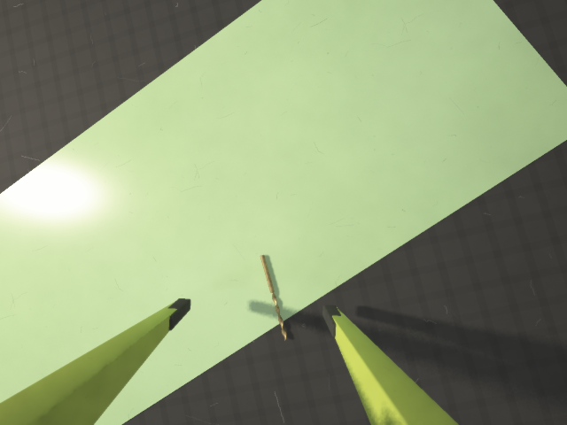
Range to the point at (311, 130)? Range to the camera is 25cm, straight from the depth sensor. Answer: 25cm
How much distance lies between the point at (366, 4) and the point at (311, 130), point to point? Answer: About 13cm
